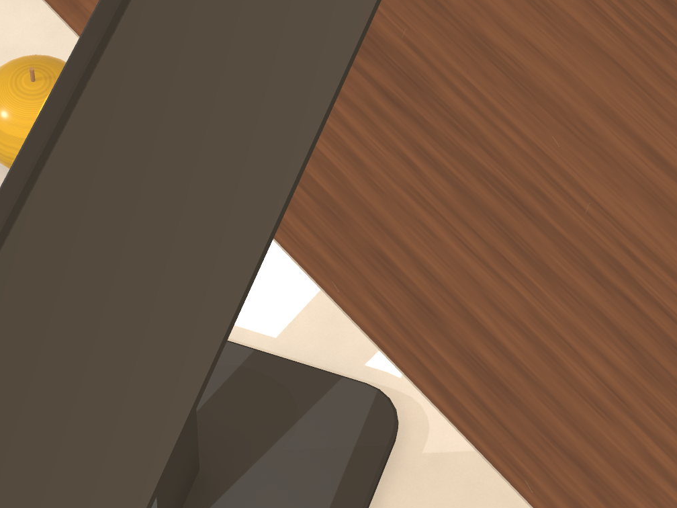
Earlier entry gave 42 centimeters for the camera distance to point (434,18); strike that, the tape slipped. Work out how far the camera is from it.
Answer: Looks like 254.9 centimeters.
